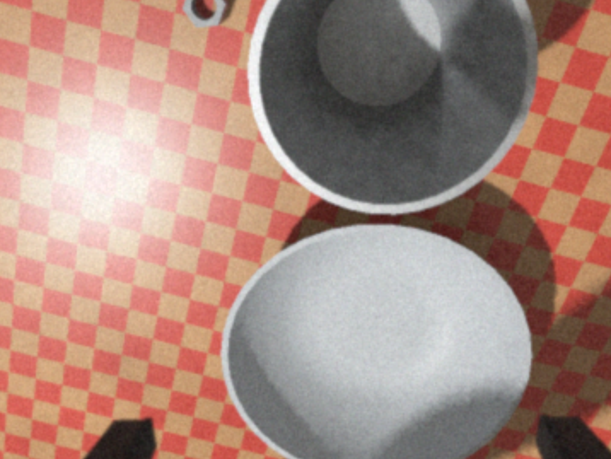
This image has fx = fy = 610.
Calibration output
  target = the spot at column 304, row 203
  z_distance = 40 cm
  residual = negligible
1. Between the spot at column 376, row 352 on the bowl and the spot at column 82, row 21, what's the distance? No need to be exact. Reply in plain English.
29 cm
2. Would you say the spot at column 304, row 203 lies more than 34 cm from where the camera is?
yes
